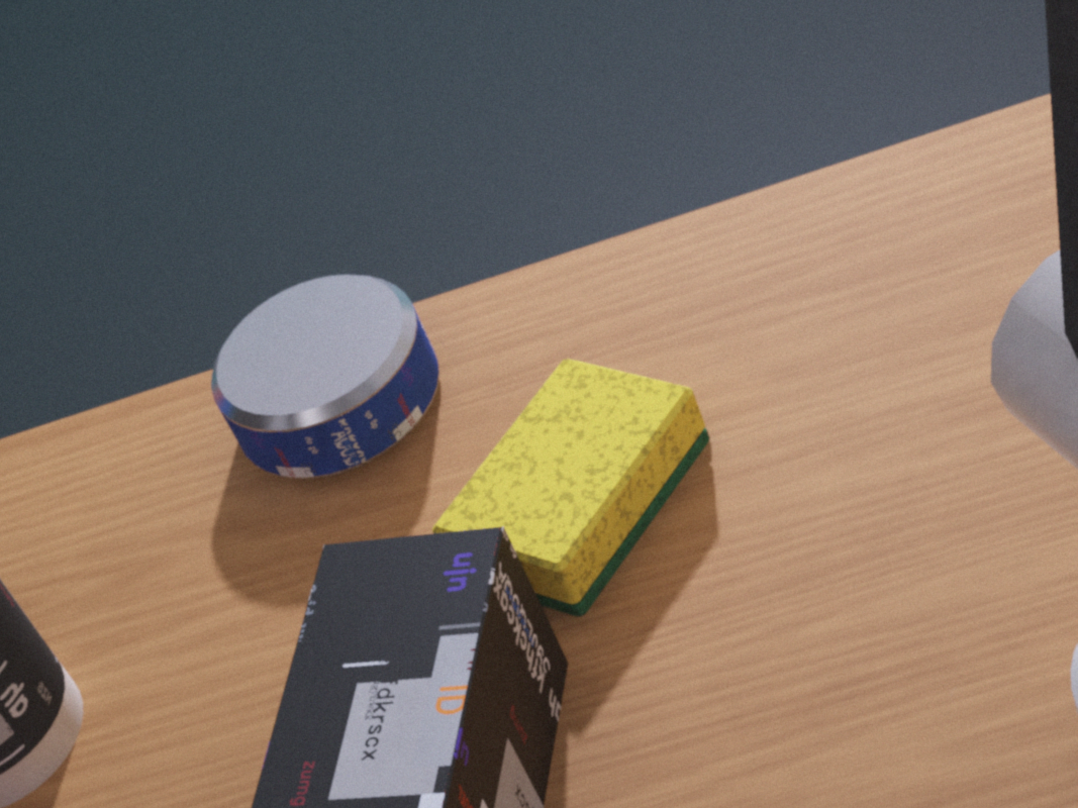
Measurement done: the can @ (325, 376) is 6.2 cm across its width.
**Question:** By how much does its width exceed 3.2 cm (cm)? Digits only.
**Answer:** 3

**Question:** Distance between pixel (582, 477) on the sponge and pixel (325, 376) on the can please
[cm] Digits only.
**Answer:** 9.2

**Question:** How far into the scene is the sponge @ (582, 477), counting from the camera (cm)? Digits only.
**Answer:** 57.5

